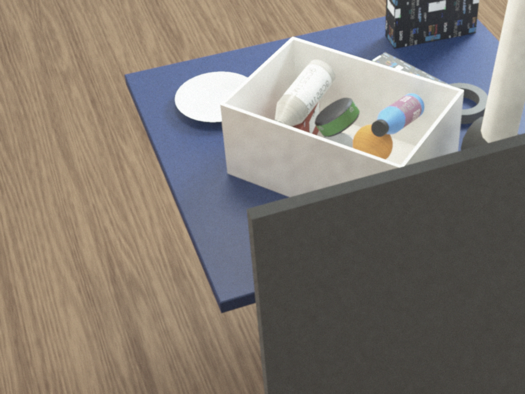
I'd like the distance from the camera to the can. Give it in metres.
1.82
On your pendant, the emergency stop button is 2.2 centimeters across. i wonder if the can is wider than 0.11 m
No
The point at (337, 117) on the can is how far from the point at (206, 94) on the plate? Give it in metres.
0.42
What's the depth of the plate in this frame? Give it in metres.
2.12
